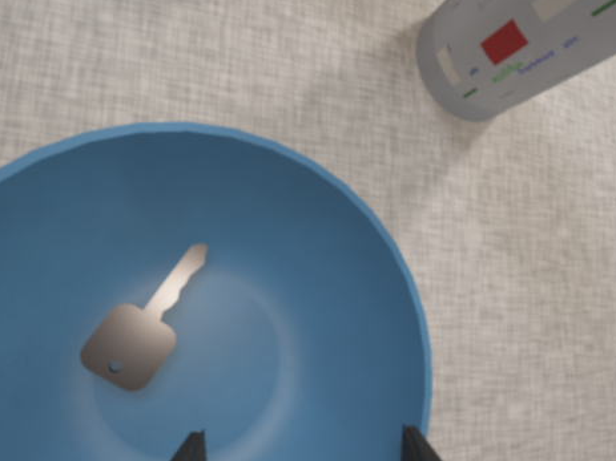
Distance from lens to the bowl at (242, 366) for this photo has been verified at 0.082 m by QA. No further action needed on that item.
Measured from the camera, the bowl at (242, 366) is 0.082 m away.
